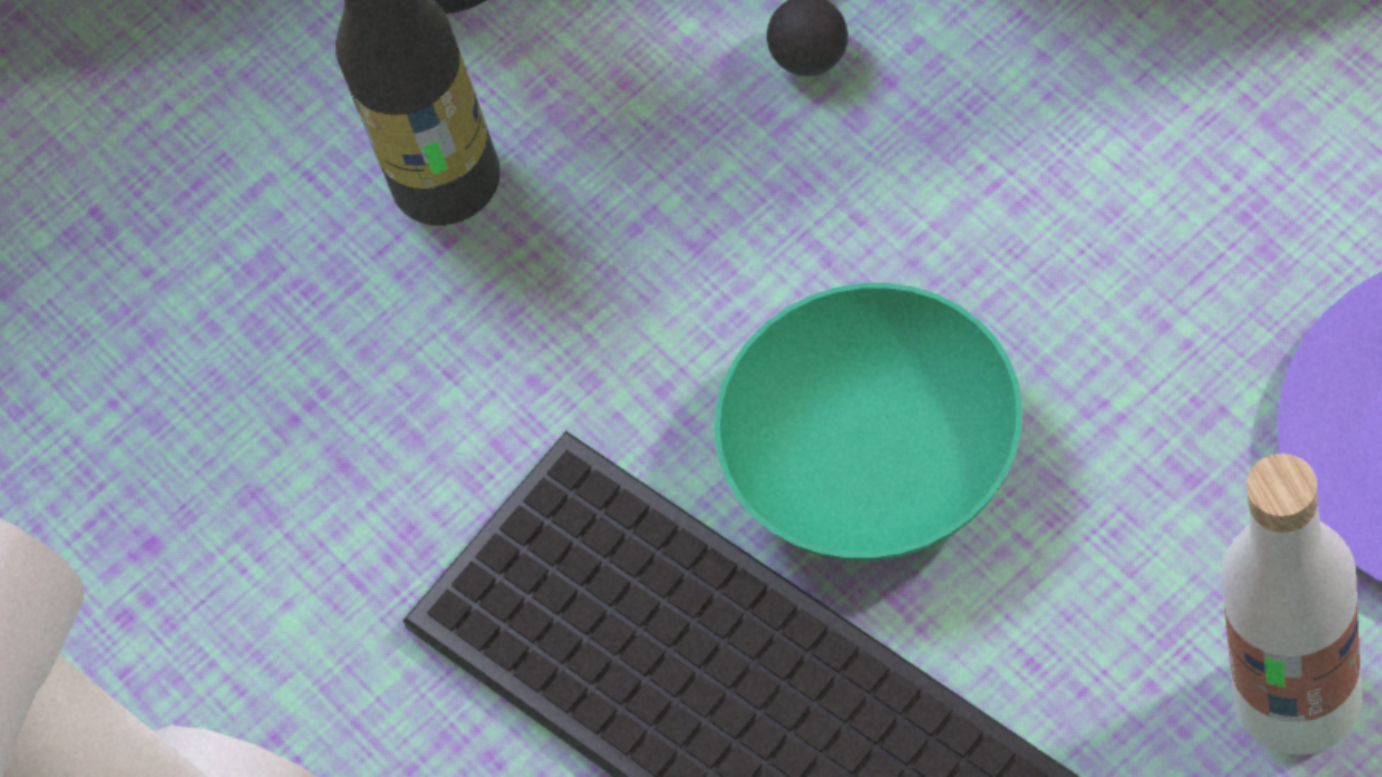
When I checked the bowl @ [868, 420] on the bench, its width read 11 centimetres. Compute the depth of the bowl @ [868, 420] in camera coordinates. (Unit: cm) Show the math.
Real size ≈ 11.0 cm (your figure)
Edges: (714, 421), (1021, 421)
Size in the image = 1021 - 714 = 307 px
Focal length ≈ 4520 px
Depth = focal length * real size / size in the image = 4520 * 11.0 / 307 = 162.0 cm
